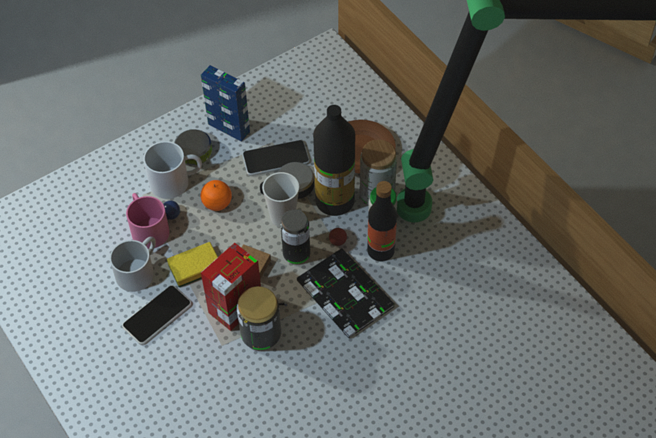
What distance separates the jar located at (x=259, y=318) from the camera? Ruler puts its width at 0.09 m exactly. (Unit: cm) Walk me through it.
Physical span ~ 9.0 cm (given)
Endpoints: (239, 321), (279, 315)
Span in the image = sqrt((279 - 239)**2 + (321 - 315)**2) = 40 px
Focal length ~ 1160 px
Distance = focal length * physical span / span in the image = 1160 * 9.0 / 40 = 261.0 cm
